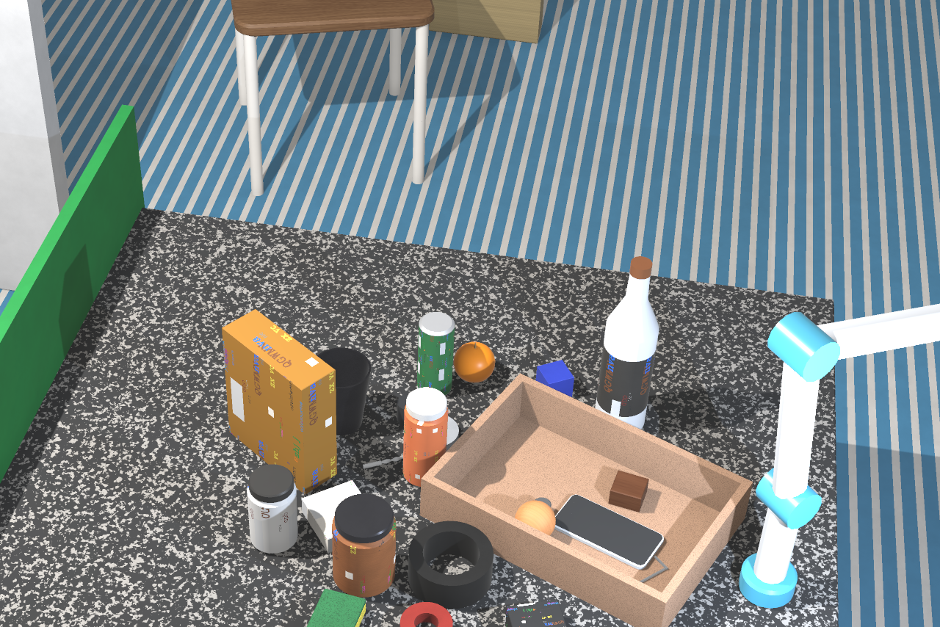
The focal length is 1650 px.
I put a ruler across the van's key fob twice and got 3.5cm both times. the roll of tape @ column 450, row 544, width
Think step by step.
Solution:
Depth ≈ 219.0 cm
Edges: (408, 564), (492, 564)
Size in pixels = 492 − 408 = 84 px
Real size = depth × size in pixels / focal length = 219.0 × 84 / 1650 = 11.1 cm
